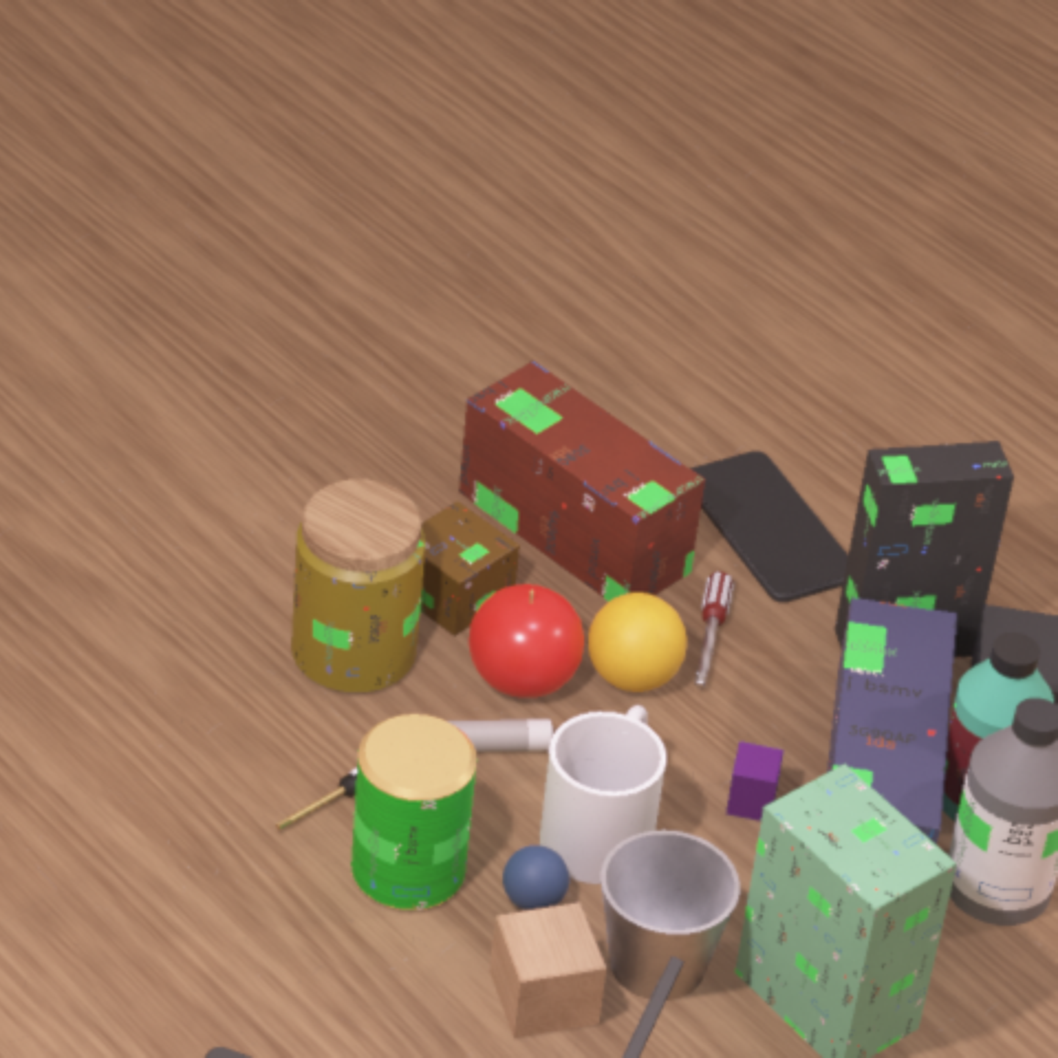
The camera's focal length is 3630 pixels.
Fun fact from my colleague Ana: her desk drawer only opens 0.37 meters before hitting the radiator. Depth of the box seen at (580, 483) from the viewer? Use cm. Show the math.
Physical size ≈ 19.3 cm
Edge pixels: (465, 408), (692, 564)
Size in the image = √((692 − 465)² + (564 − 408)²) = 275 px
Distance = focal length × physical size / size in the image = 3630 × 19.3 / 275 = 254.8 cm
